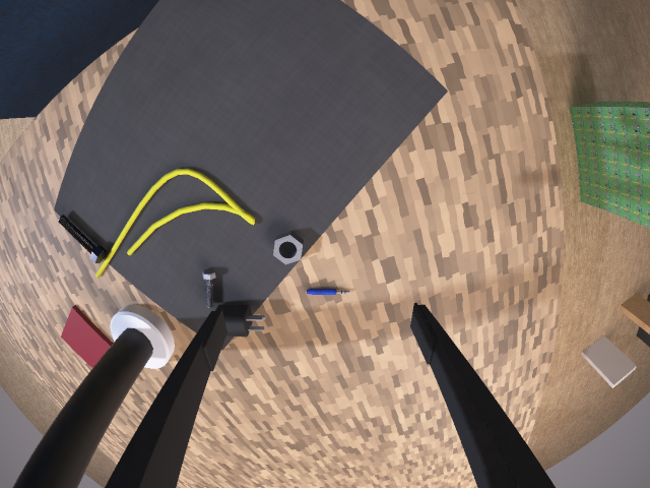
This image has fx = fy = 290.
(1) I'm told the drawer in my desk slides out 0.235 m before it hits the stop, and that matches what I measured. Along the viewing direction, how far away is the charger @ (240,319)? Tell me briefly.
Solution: Maybe 0.27 m.
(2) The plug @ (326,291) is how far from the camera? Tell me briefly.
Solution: About 0.289 m.
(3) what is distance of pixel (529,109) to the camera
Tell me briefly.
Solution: Pixel (529,109) sits about 0.232 m away.
